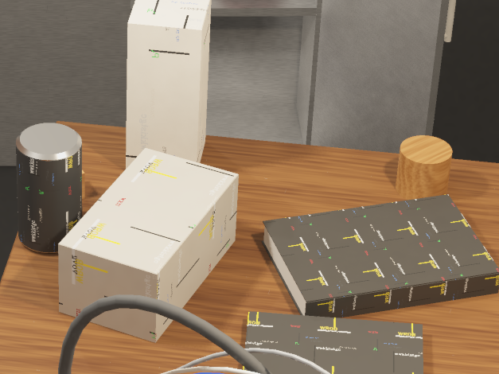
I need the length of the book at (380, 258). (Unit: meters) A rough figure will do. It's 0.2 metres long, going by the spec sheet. The true length of the book at (380, 258), not its pixel size, is 0.2 metres.
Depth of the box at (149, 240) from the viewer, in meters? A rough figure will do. Measured from the camera, the box at (149, 240) is 1.8 metres away.
